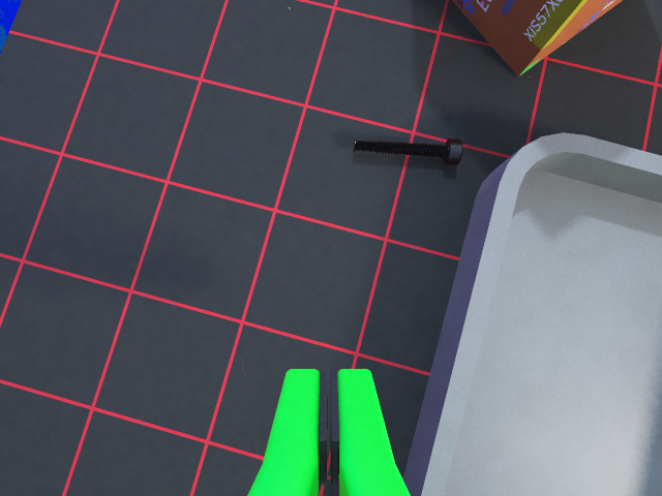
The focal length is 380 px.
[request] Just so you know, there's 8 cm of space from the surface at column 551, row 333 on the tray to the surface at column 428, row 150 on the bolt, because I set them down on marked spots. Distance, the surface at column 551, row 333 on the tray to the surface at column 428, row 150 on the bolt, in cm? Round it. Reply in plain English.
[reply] I get 8 cm.
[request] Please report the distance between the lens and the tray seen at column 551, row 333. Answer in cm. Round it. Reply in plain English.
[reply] The depth is 14 cm.
